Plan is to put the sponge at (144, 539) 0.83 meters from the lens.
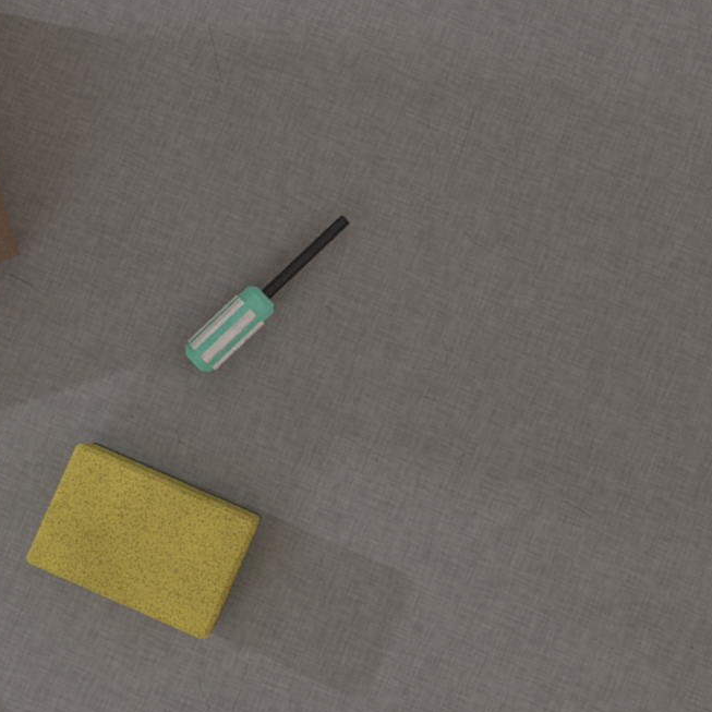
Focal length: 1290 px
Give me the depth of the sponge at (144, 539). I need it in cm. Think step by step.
True size ~ 9.4 cm
Edge pixels: (53, 498), (235, 578)
Apparent size = sqrt((235 - 53)**2 + (578 - 498)**2) = 199 px
Depth = focal length * true size / apparent size = 1290 * 9.4 / 199 = 60.9 cm
